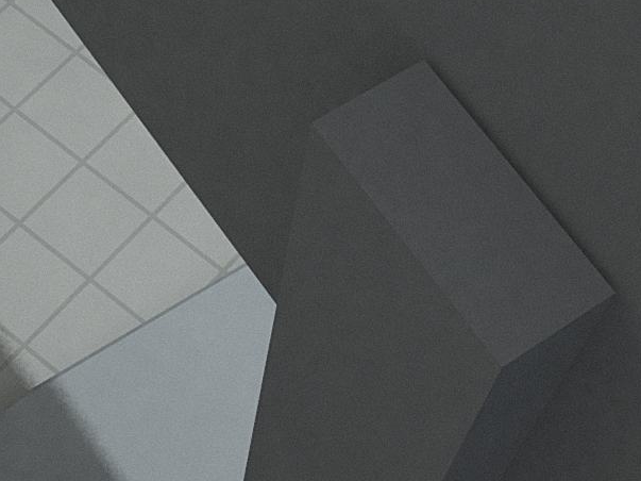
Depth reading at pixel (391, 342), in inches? 12.3 in.
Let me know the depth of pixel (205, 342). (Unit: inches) 22.2 in.
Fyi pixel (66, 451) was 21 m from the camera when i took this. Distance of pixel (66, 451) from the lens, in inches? Roughly 21.3 in. The 21 m figure must have the wrong number or unit.
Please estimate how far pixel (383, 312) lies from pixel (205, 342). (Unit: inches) 10.3 in.
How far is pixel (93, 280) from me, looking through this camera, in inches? 22.9 in.
